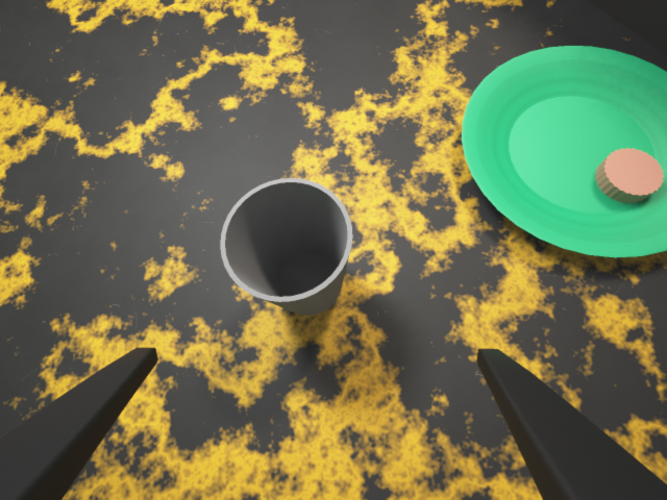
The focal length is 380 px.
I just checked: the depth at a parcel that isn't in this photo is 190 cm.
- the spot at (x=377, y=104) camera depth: 39.2 cm
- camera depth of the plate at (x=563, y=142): 35.5 cm
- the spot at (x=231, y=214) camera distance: 24.1 cm
